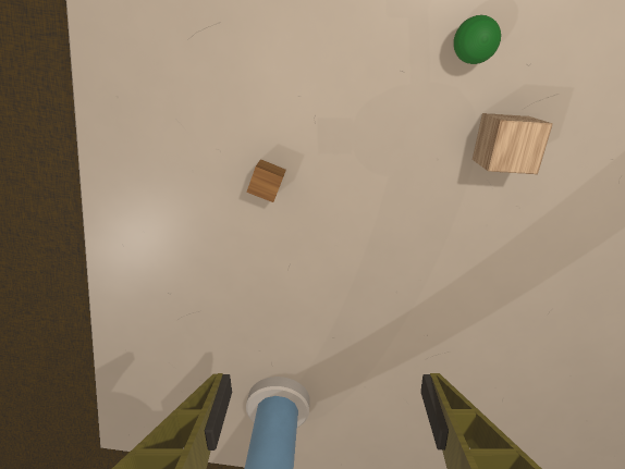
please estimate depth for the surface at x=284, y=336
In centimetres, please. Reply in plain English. The camera is 51.2 cm from the surface at x=284, y=336.
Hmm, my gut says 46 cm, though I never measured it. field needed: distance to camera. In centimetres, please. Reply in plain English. About 51.2 cm.
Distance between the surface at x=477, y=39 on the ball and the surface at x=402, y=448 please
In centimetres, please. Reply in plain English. They're about 57.5 cm apart.
